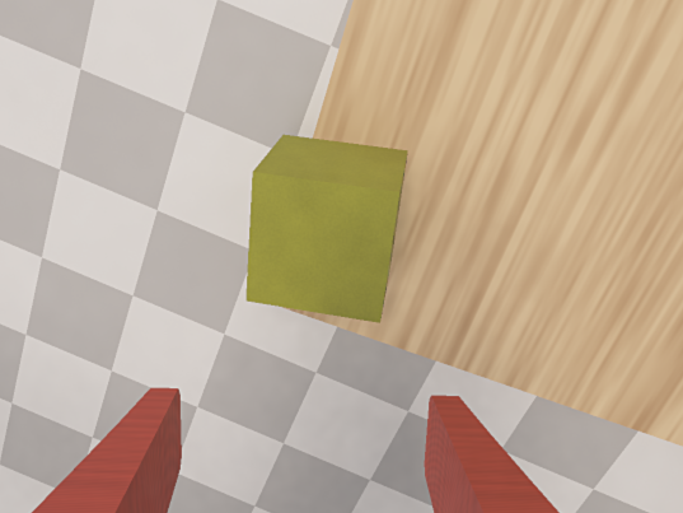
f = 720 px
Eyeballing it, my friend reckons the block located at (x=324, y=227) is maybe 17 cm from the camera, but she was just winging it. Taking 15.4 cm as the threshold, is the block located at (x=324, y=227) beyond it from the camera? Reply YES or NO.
YES
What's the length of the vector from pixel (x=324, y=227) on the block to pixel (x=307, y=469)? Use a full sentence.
From pixel (x=324, y=227) on the block to pixel (x=307, y=469) it is 14.9 cm.
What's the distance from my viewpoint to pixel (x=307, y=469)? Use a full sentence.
The camera is separated from pixel (x=307, y=469) by 33 cm.
